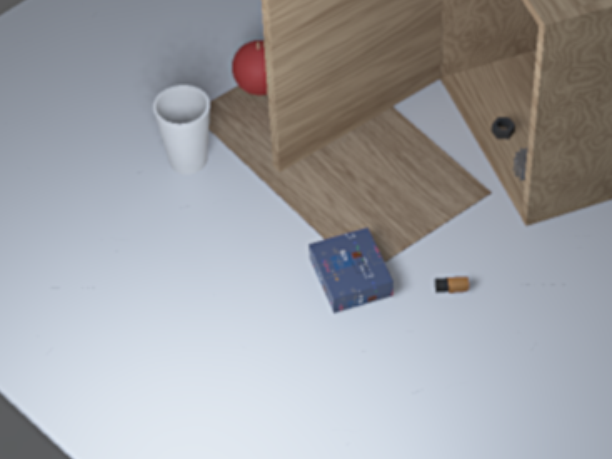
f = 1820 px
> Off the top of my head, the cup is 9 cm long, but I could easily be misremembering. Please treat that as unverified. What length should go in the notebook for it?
11 cm, roughly.
